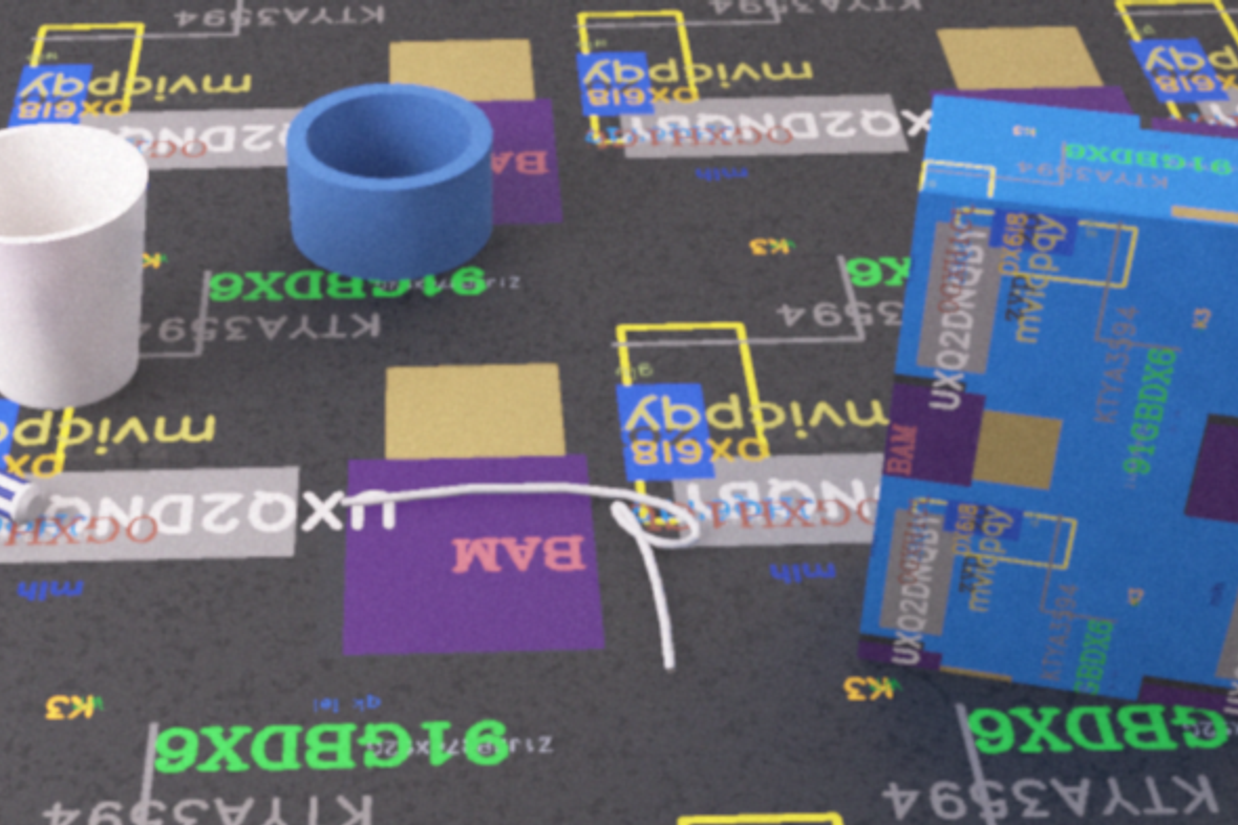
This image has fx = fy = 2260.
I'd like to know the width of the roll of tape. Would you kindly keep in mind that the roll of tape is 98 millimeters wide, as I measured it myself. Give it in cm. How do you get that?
Actual span = 9.8 cm (as stated)
So the width is 9.8 cm.
